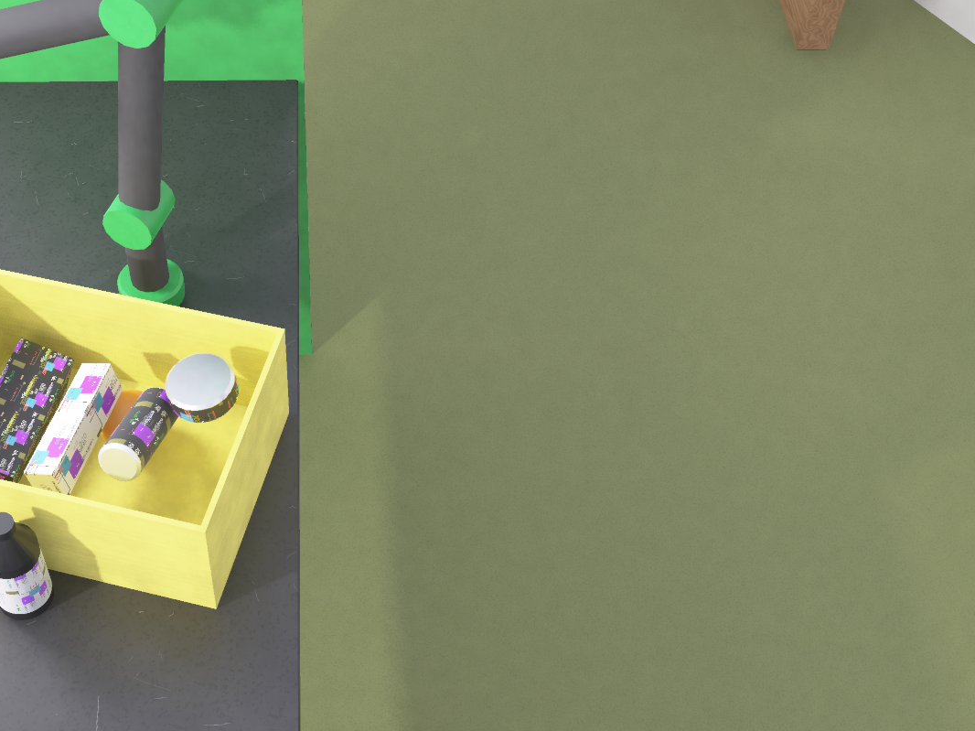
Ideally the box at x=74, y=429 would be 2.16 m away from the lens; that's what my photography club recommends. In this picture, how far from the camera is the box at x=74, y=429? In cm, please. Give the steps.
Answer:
Real span: about 5.7 cm
Endpoints: (54, 416), (97, 438)
Apparent span = sqrt((97 - 54)^2 + (438 - 416)^2) = 48 px
Focal length: about 1370 px
Distance from the camera = focal length * real span / apparent span = 1370 * 5.7 / 48 = 162.7 cm
